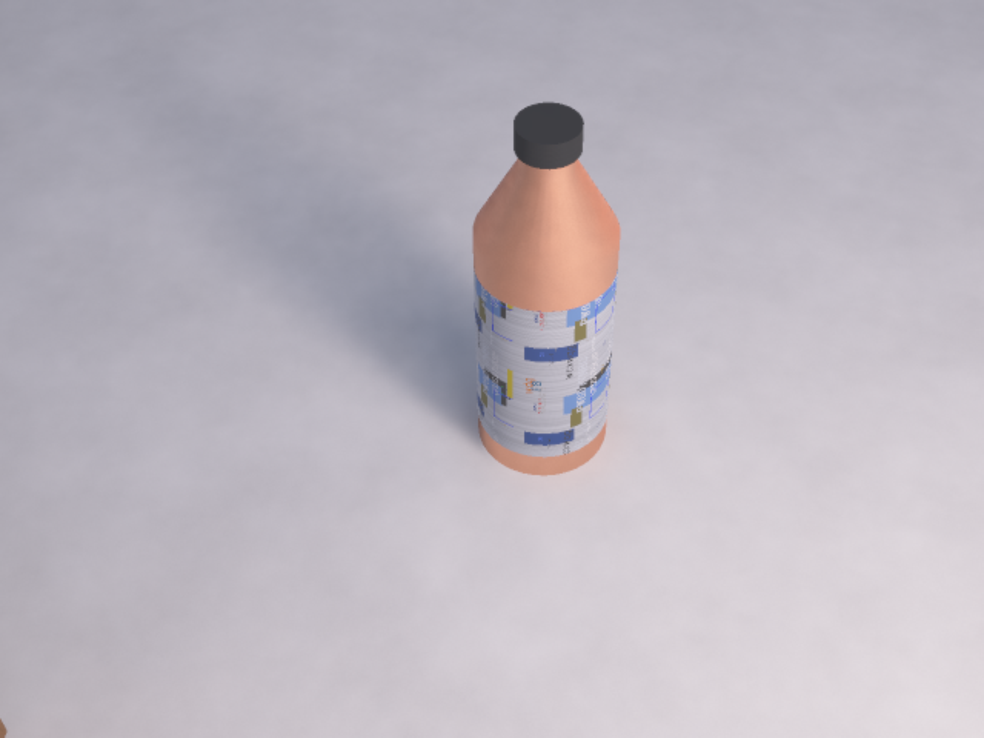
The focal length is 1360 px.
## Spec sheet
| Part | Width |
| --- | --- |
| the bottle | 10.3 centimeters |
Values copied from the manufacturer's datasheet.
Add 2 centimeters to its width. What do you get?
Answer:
That comes to 12.3 centimeters.
